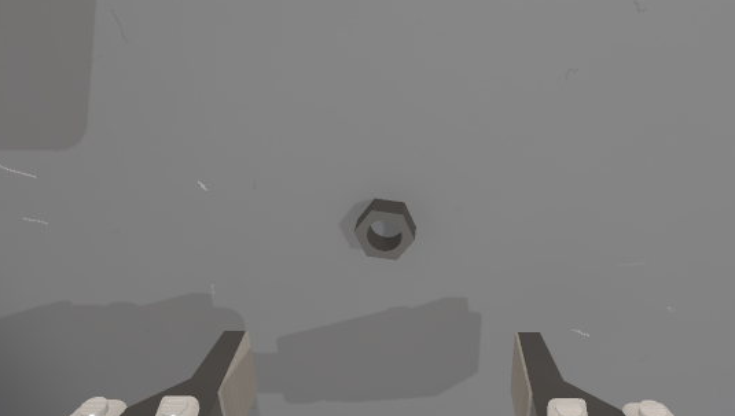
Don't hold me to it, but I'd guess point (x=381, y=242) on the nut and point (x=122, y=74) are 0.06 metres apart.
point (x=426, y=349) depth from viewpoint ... 0.16 metres
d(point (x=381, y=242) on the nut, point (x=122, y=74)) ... 0.07 metres
